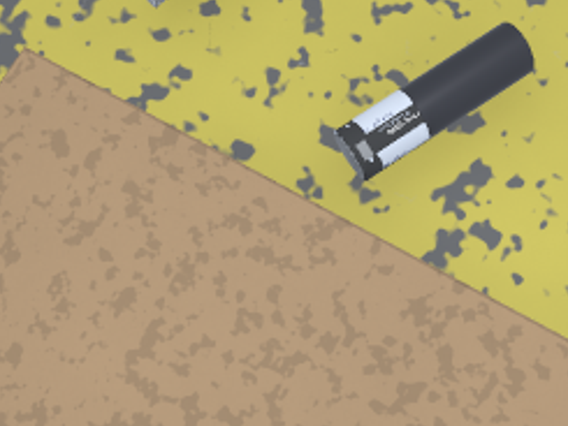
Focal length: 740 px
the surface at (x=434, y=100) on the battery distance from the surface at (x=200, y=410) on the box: 0.126 metres.
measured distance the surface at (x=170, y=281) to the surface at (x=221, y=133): 0.11 metres.
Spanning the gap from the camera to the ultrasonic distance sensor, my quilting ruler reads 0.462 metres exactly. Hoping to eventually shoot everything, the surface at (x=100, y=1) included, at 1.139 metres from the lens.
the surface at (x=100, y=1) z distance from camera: 0.266 metres.
